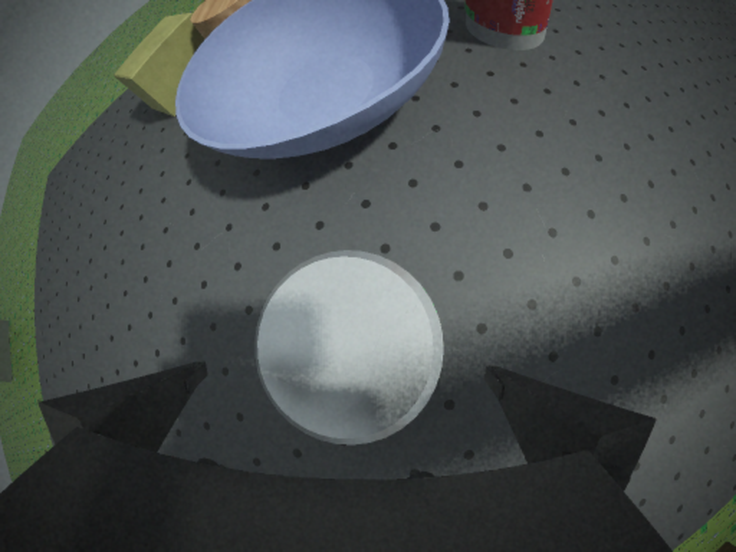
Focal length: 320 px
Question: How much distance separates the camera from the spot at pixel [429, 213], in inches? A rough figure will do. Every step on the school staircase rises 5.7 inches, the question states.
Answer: About 7 inches

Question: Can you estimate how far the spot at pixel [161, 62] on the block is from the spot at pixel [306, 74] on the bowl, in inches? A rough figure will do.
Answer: About 5 inches

